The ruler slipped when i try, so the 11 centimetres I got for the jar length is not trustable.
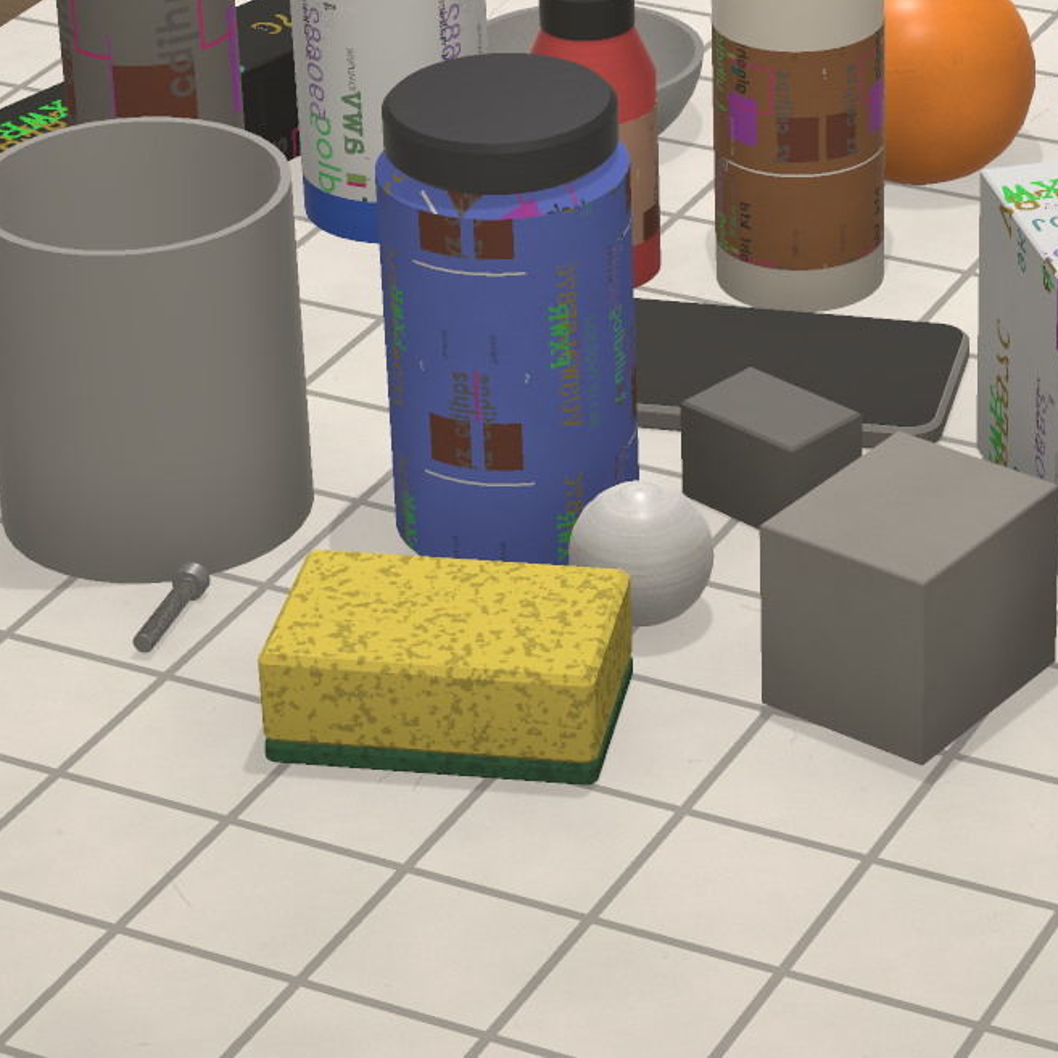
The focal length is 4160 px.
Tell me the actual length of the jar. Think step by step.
Depth ≈ 115.1 cm
Edges: (499, 53), (514, 560)
Size in the image = sqrt((514 - 499)^2 + (560 - 53)^2) = 507 px
Real size = depth * size in the image / focal length = 115.1 * 507 / 4160 = 14.0 cm
